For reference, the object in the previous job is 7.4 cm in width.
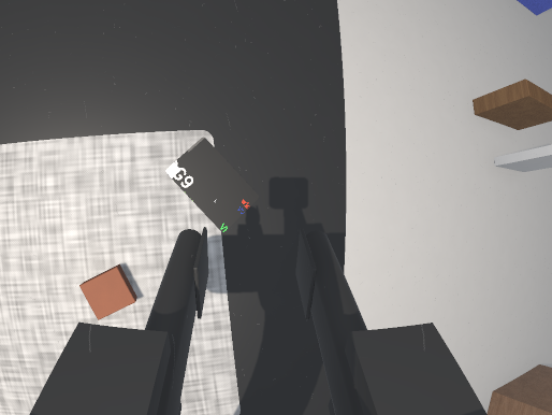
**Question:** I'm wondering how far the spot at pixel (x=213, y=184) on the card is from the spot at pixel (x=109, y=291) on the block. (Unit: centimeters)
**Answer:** 14.7 cm

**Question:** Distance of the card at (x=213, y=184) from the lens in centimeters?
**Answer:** 34.1 cm

